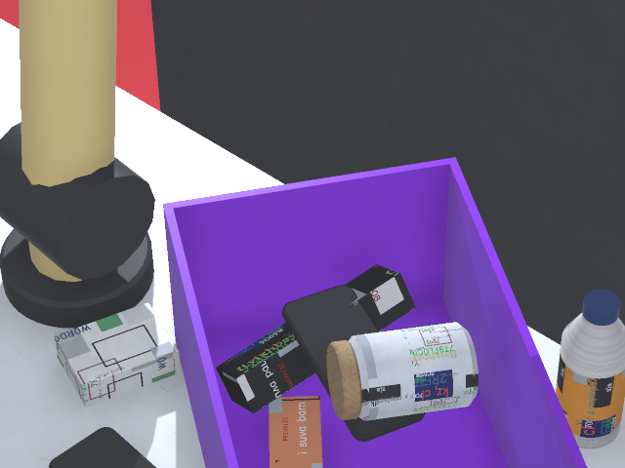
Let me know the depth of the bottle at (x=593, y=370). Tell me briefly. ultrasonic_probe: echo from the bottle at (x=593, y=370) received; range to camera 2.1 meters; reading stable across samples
Depth: 2.1 meters.
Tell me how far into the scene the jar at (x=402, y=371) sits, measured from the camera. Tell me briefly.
The depth is 2.04 meters.
